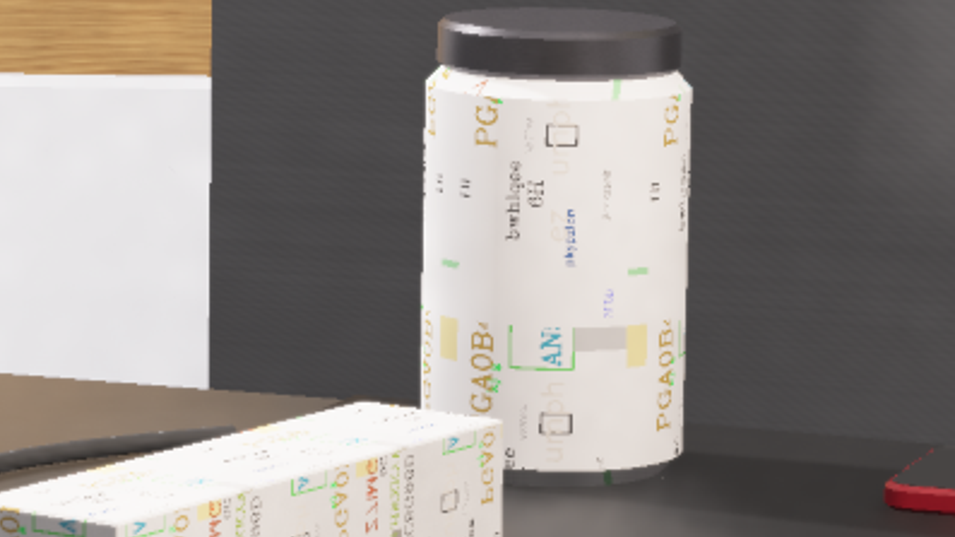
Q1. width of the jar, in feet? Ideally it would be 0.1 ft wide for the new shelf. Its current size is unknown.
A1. 0.3 ft

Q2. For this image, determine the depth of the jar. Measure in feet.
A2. 5.2 ft

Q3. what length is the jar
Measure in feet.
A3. 0.5 ft

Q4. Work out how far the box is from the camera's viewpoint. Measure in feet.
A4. 4.5 ft

